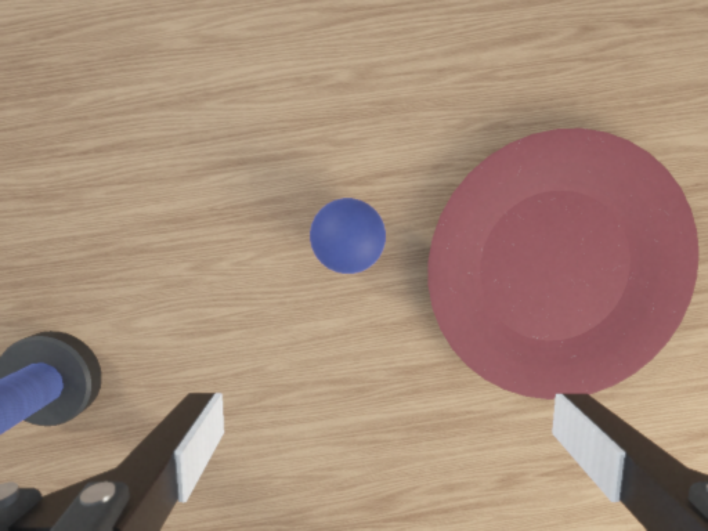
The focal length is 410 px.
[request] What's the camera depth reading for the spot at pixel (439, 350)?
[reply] approx. 0.411 meters
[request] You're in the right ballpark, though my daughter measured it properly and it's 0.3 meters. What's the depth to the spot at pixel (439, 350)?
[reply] 0.3 meters
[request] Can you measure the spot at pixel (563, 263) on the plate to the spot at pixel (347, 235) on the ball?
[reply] approx. 0.162 meters
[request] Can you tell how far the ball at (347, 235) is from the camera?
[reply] approx. 0.239 meters
